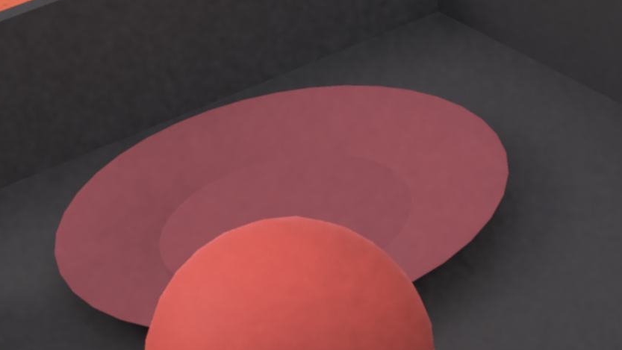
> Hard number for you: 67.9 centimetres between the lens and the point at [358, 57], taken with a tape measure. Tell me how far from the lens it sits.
67.9 centimetres
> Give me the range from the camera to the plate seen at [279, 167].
59.5 centimetres
